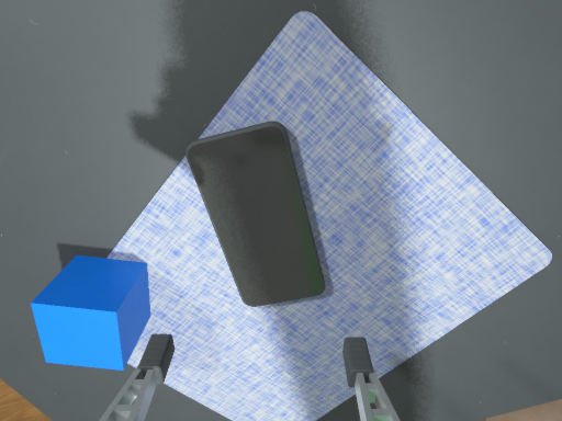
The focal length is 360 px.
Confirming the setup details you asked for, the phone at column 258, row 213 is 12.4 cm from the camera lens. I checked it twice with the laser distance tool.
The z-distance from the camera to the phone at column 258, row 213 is 12.4 cm.
